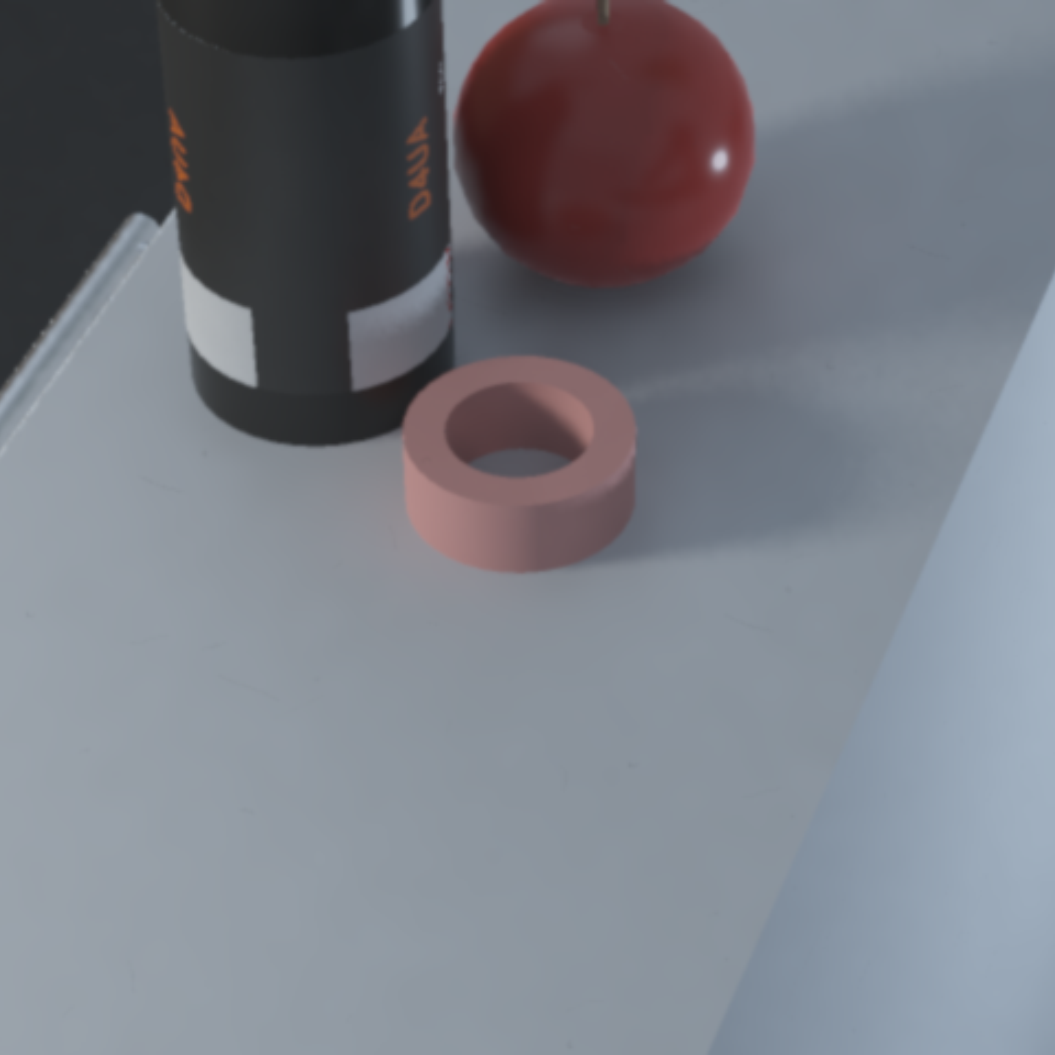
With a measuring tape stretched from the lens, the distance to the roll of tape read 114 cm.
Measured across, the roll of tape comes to 7 cm.
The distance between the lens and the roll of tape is 114 cm.
